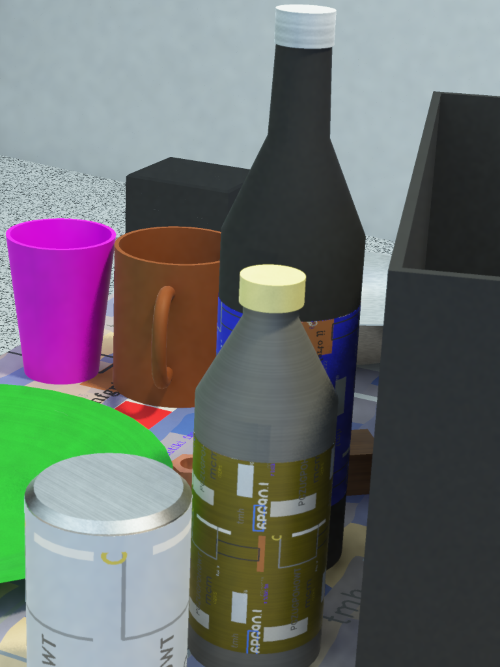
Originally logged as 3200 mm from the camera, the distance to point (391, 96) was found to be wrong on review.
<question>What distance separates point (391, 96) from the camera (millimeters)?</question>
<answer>3401</answer>
